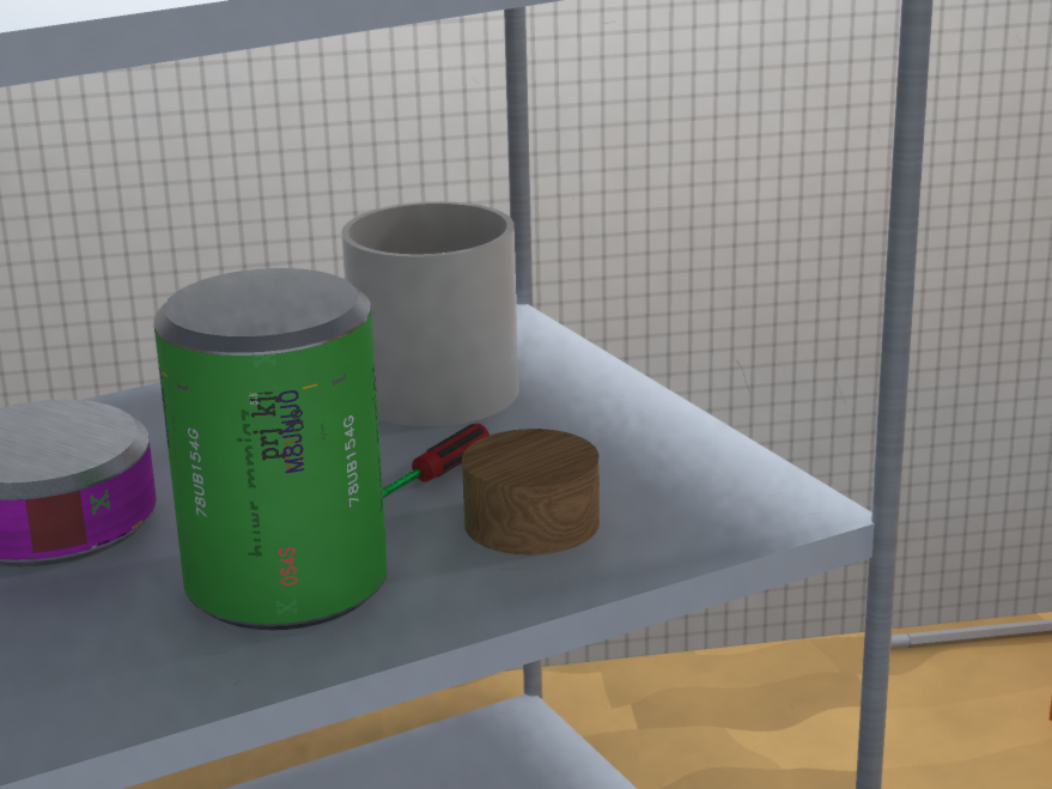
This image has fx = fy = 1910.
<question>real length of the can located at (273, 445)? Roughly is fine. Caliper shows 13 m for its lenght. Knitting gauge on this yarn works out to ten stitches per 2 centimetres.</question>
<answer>Roughly 13 centimetres. The 13 m figure must have the wrong number or unit.</answer>
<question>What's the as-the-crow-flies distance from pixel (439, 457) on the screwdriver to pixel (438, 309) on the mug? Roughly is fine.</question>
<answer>7 centimetres.</answer>
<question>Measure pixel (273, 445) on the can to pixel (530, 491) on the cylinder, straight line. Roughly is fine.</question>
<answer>11 centimetres.</answer>
